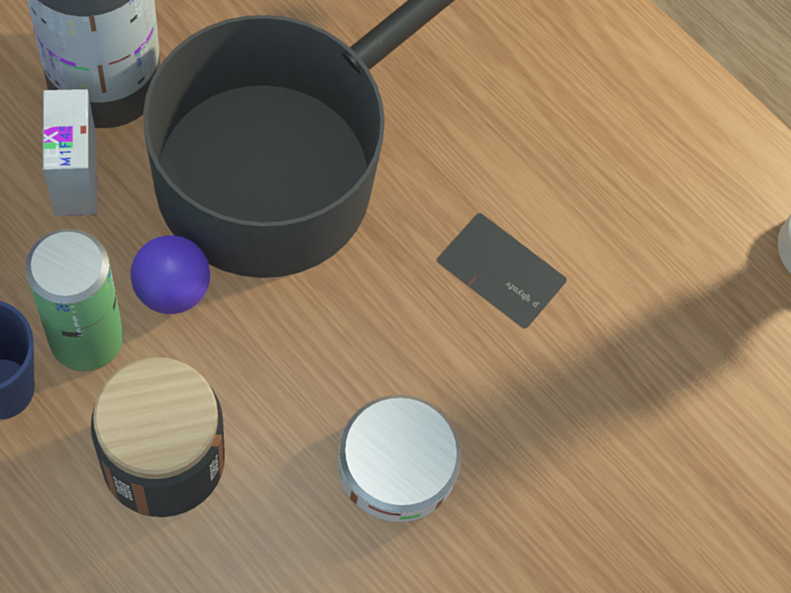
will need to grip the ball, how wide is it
I'd put it at 5.5 centimetres.
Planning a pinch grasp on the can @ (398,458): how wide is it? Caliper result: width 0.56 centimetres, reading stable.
0.56 centimetres can't be right. It looks like about 8.4 centimetres.
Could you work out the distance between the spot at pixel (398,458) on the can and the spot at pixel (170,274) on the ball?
roughly 20.5 centimetres
